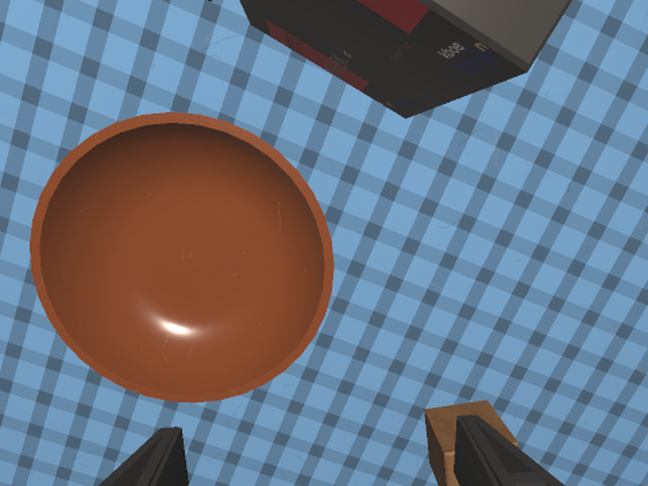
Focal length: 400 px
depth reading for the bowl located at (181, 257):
145 millimetres.
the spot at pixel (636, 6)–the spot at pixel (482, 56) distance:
118 millimetres.
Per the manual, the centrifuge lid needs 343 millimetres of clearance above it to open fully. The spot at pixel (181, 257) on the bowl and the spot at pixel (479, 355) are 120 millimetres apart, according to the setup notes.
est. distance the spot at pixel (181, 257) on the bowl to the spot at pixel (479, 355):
120 millimetres.
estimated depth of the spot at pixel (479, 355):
159 millimetres.
